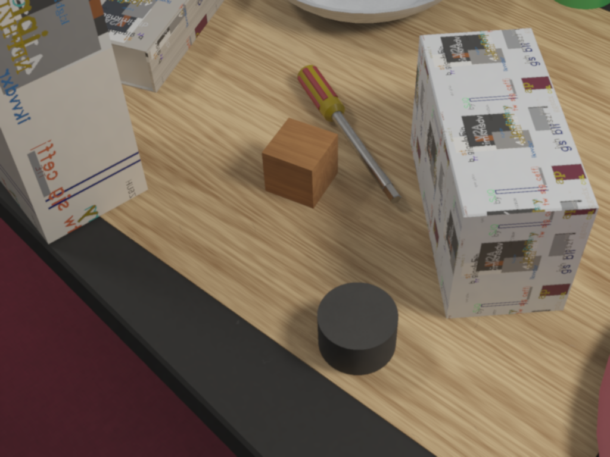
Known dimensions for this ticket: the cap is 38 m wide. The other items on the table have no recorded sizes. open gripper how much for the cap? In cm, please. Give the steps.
38 m can't be right, so I'll go by the picture.
Depth ≈ 41.4 cm
Opposite edges: (317, 328), (397, 328)
Size in the image = 397 - 317 = 80 px
Focal length ≈ 870 px
True size = depth × size in the image / focal length = 41.4 × 80 / 870 = 3.8 cm
